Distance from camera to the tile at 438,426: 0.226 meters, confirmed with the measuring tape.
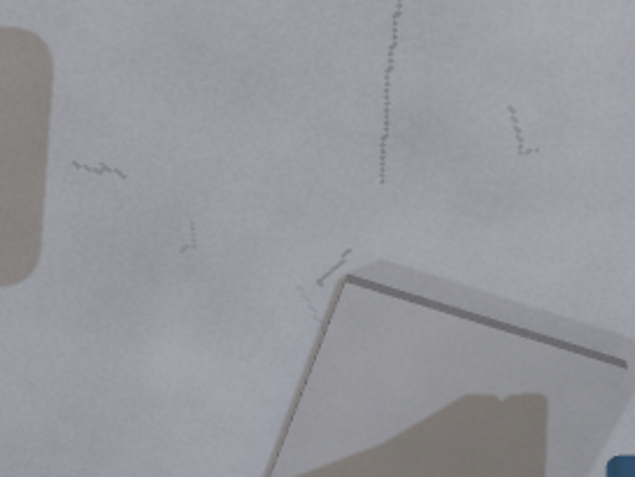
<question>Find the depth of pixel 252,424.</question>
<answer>approximately 0.236 meters</answer>
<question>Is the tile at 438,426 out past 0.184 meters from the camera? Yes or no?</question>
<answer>yes</answer>
